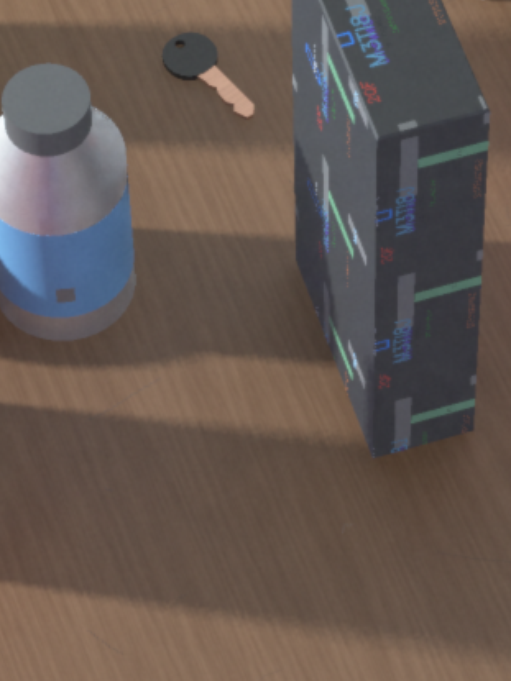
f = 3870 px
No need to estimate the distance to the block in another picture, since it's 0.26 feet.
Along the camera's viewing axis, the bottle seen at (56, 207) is 4.3 feet out.
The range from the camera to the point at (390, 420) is 4.4 feet.
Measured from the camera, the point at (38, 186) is 4.3 feet away.
